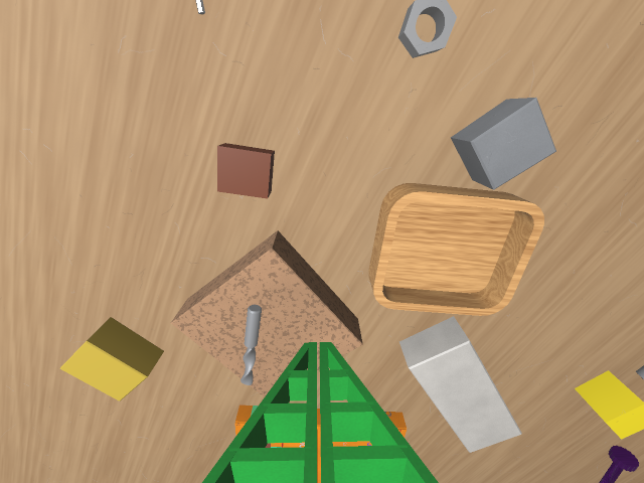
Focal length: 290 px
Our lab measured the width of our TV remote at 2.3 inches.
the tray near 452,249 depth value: 9.1 inches
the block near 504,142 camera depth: 6.8 inches
